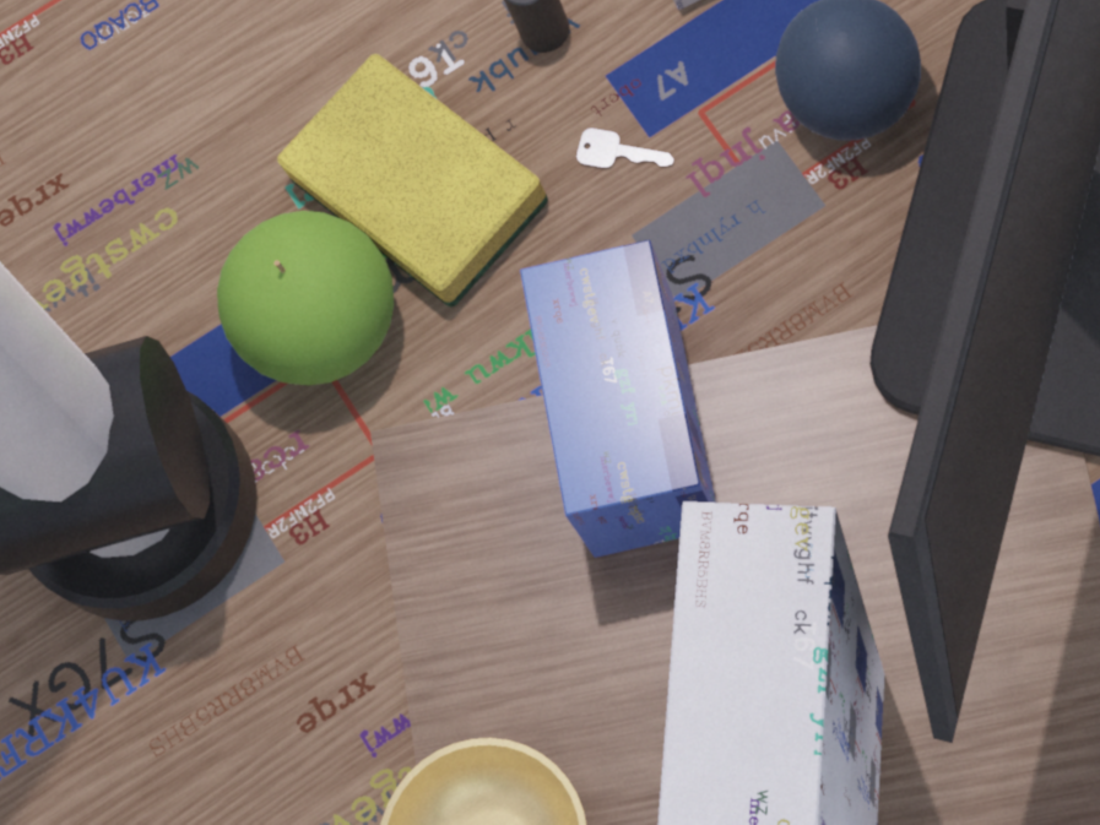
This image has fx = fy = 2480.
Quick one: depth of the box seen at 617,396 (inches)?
43.4 inches
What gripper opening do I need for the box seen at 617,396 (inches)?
2.6 inches
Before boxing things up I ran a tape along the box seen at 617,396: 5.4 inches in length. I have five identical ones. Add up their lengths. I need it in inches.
27 inches
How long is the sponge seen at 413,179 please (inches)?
4.6 inches
